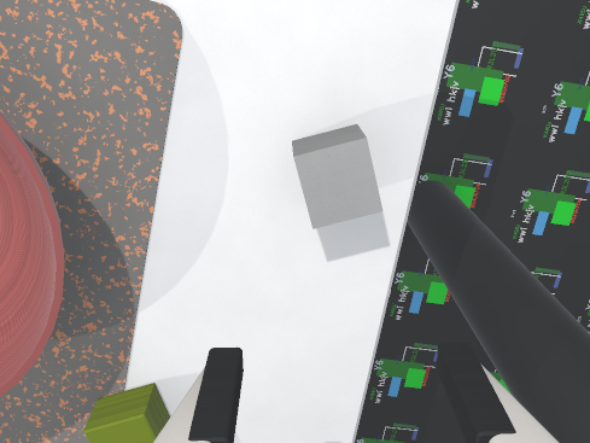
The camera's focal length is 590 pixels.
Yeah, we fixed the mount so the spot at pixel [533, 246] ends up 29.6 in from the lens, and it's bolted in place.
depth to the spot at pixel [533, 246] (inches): 29.6
